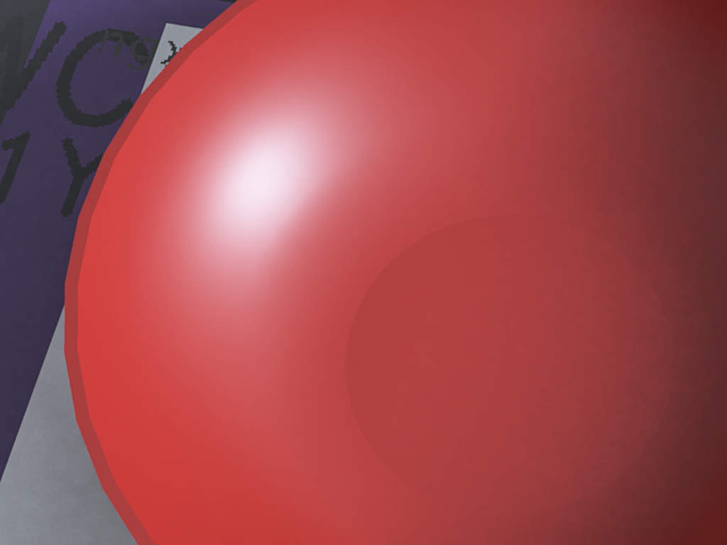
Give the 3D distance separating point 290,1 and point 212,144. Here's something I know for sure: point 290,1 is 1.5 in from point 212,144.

1.5 in

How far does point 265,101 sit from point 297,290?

1.8 in

